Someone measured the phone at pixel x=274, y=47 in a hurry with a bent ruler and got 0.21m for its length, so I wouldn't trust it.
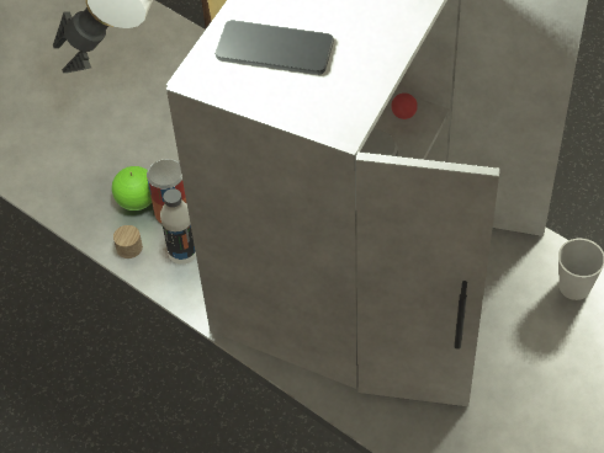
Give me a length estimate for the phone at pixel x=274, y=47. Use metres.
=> 0.15m
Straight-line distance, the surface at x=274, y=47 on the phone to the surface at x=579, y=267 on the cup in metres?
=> 0.8m
